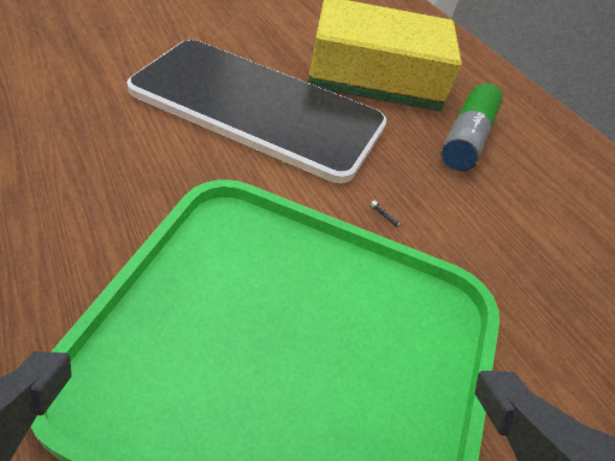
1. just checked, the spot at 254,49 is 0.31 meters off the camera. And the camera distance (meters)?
Depth: 0.31 meters.
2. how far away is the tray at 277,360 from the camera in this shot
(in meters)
0.168 meters.
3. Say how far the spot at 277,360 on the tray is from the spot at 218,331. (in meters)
0.023 meters
